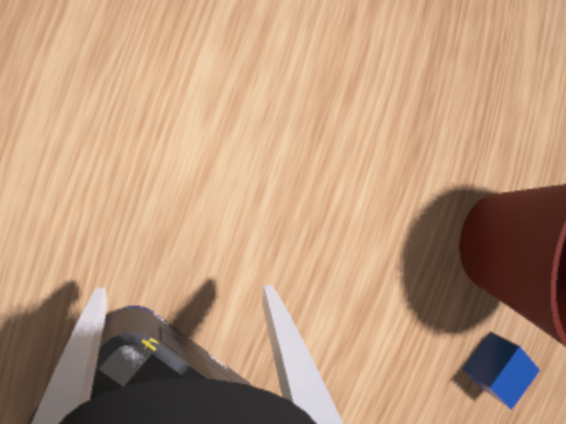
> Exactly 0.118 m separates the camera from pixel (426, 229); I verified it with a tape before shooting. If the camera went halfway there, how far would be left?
0.059 m
